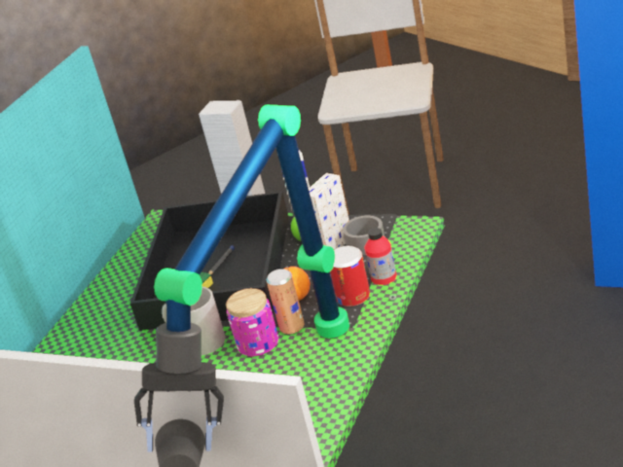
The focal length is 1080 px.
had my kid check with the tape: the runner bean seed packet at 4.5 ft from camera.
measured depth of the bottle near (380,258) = 7.5 ft
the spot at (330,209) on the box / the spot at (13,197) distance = 2.3 ft
